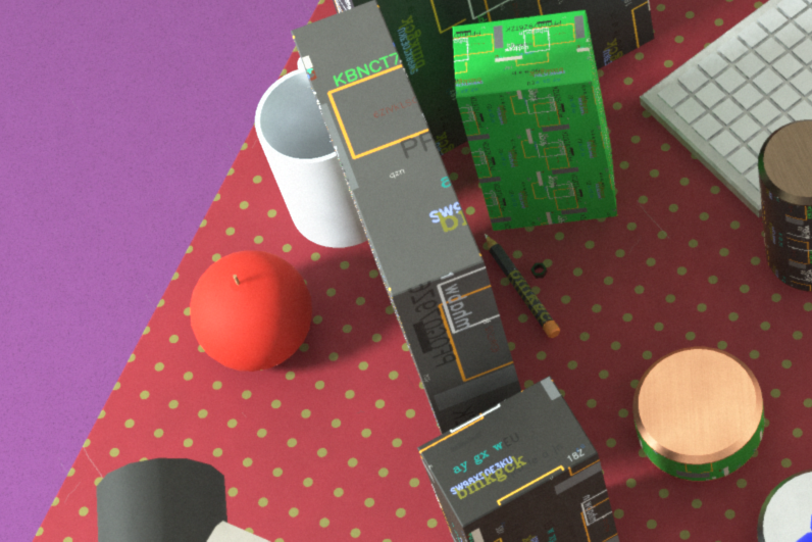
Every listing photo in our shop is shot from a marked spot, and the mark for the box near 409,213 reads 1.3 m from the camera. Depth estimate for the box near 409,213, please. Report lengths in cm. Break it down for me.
Distance from the camera ≈ 130.0 cm (given)
So the depth is 130.0 cm.
